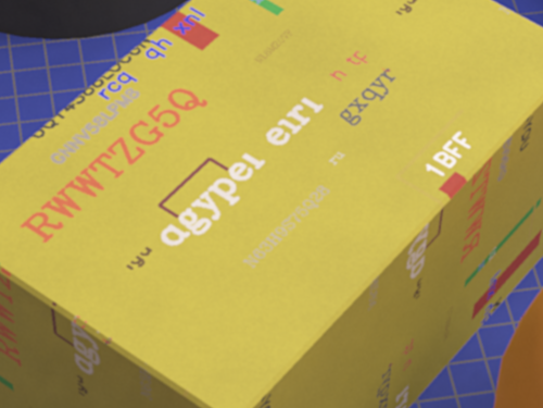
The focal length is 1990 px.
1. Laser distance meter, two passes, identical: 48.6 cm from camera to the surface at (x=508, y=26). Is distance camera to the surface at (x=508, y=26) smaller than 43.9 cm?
nope
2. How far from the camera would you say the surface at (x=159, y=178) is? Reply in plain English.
That's 45.3 cm.
